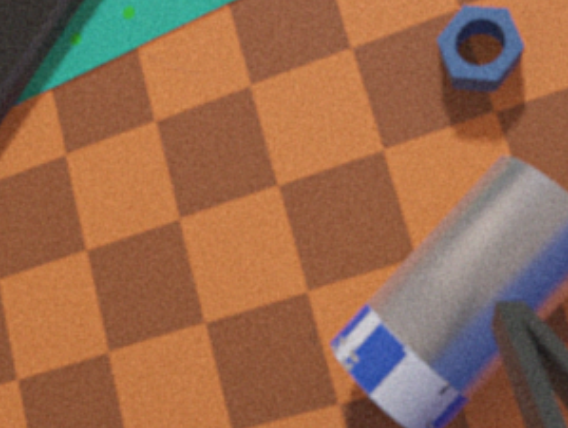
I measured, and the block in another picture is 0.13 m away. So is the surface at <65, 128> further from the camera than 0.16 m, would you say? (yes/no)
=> Yes
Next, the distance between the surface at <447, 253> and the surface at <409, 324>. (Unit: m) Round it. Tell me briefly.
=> Around 0.02 m, point to point.
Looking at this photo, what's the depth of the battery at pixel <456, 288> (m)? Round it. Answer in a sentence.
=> It's roughly 0.14 m from the lens.
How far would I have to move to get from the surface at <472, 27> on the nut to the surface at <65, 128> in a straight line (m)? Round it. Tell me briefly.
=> Straight line: 0.13 m.
